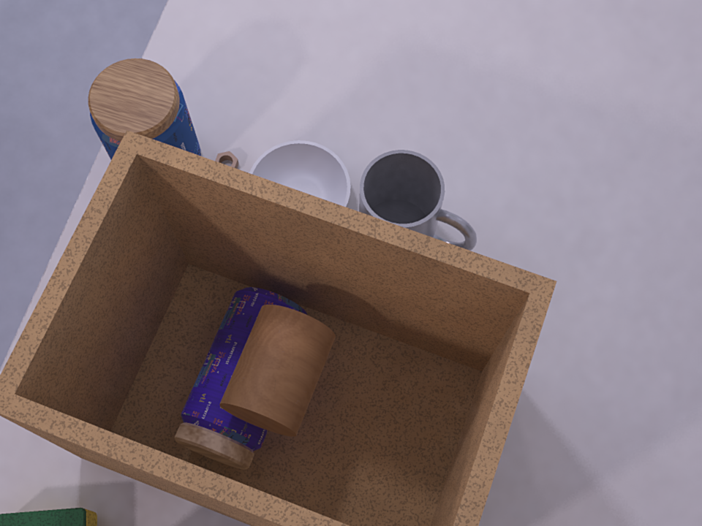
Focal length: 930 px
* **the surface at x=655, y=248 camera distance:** 83.1 centimeters
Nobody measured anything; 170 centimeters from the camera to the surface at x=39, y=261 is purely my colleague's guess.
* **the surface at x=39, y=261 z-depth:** 168.8 centimeters
